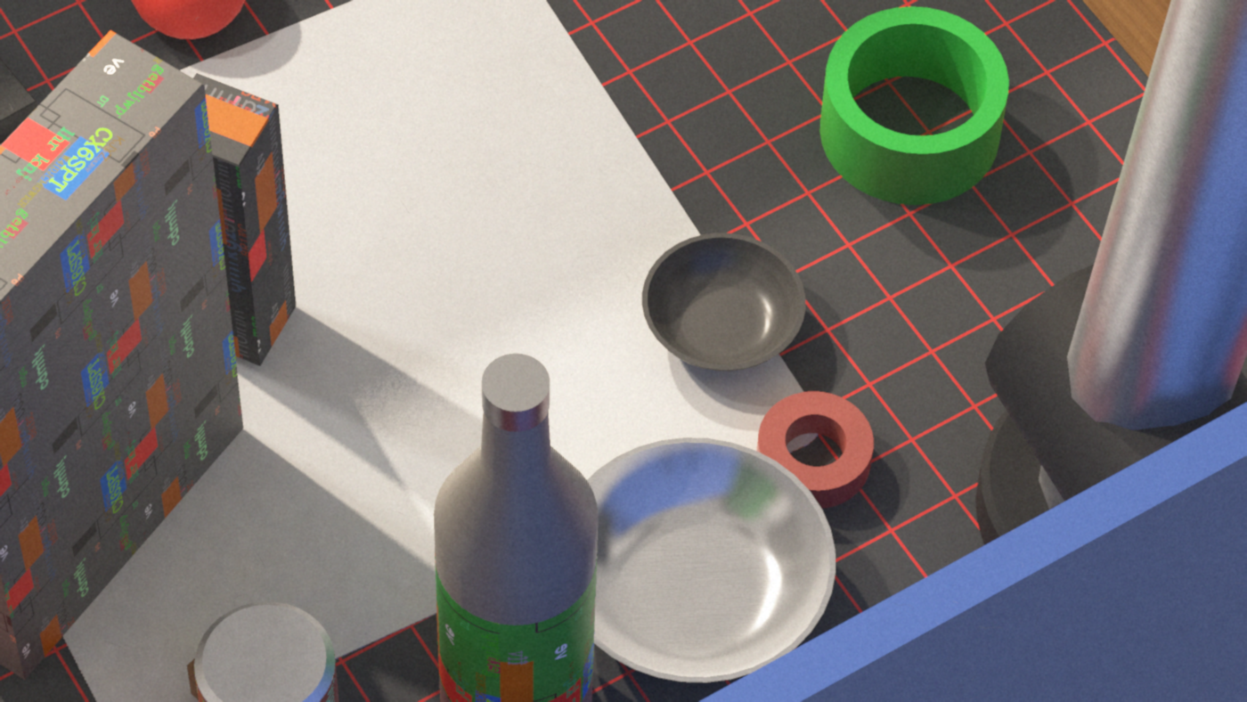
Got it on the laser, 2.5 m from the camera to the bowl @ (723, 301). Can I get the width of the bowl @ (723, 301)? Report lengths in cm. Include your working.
Distance ≈ 250.0 cm (your figure)
Endpoints: (642, 302), (804, 302)
Size in the image = 804 − 642 = 162 px
Focal length ≈ 3840 px
True size = distance × size in the image ÷ focal length = 250.0 × 162 ÷ 3840 = 10.5 cm
